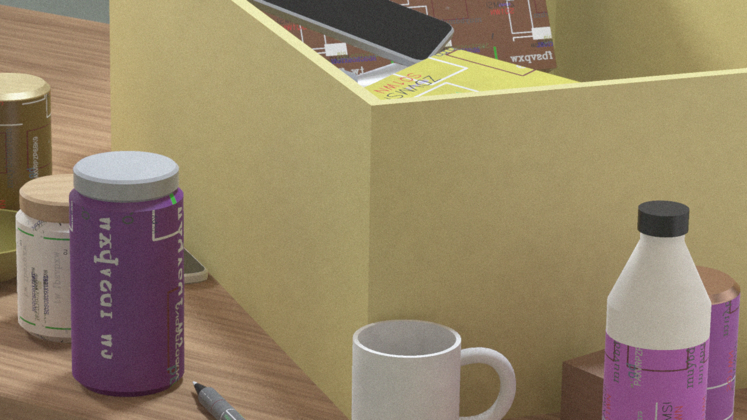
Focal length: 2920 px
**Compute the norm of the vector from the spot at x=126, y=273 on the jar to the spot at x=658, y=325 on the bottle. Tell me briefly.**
I'd say 0.38 meters.

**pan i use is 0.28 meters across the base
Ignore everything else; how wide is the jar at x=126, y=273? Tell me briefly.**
Maybe 0.07 meters.

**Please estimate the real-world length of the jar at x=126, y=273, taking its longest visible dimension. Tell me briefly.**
I'd put the jar at x=126, y=273 at 0.16 meters.

